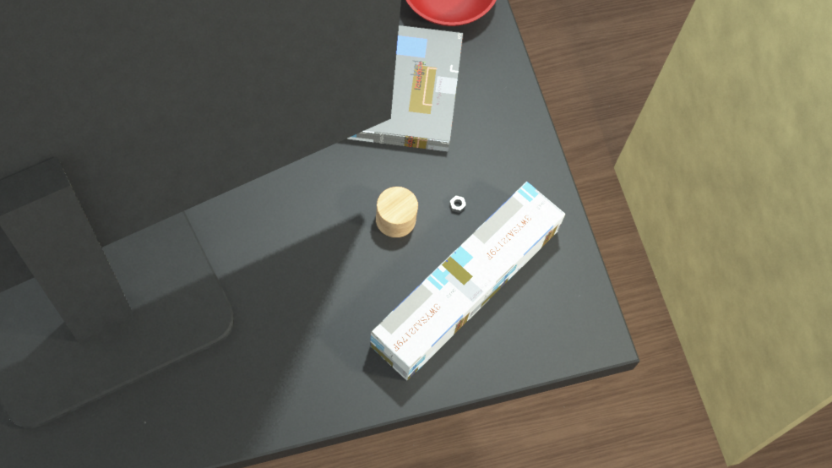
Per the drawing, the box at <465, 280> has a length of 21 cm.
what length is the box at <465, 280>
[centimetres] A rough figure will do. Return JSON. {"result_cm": 21}
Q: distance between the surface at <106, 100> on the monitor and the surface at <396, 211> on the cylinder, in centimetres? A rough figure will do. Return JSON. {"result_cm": 36}
